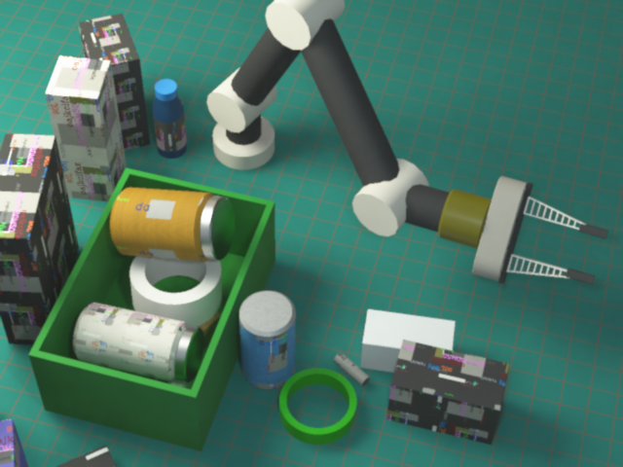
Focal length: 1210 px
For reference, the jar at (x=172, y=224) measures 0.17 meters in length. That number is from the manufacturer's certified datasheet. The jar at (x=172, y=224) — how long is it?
0.17 meters
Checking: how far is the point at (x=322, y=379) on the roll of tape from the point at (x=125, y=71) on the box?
0.56 meters
